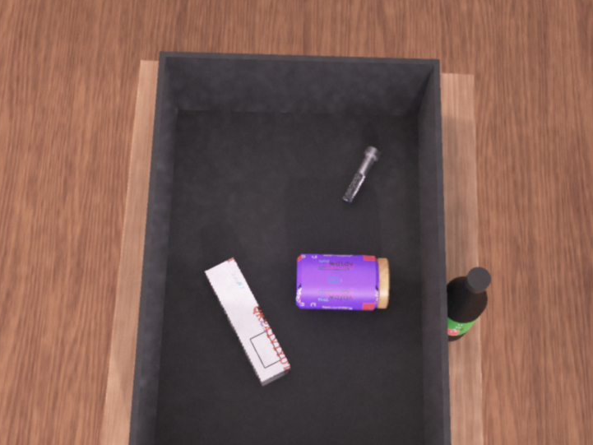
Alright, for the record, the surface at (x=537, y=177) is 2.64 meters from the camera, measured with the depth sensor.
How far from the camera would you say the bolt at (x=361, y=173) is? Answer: 1.73 meters
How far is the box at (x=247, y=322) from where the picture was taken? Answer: 1.61 meters
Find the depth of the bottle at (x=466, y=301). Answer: 1.46 meters
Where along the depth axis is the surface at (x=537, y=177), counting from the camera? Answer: 2.64 meters
